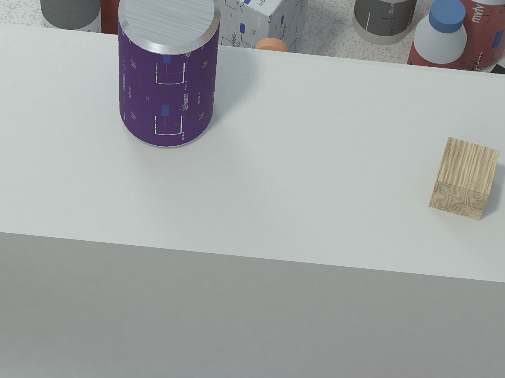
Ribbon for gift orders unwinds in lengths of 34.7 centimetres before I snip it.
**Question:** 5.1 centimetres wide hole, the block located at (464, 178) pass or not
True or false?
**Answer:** true

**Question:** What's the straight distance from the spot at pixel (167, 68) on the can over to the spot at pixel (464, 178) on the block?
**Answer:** 21.6 centimetres

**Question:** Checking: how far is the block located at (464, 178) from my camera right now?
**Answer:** 108.9 centimetres

